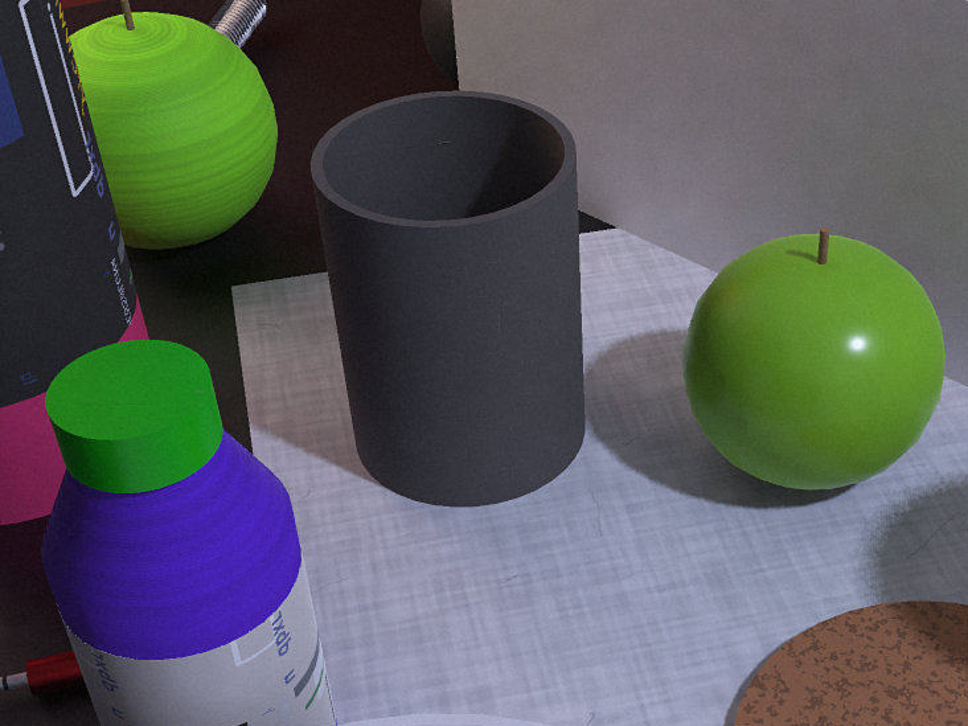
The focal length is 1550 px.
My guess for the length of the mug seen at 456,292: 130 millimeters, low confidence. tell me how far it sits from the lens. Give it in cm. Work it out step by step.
True size ≈ 11.5 cm
Opposite edges: (441, 91), (456, 506)
Apparent size = sqrt((456 - 441)^2 + (506 - 91)^2) = 415 px
Distance from the camera = focal length * true size / apparent size = 1550 * 11.5 / 415 = 43.0 cm
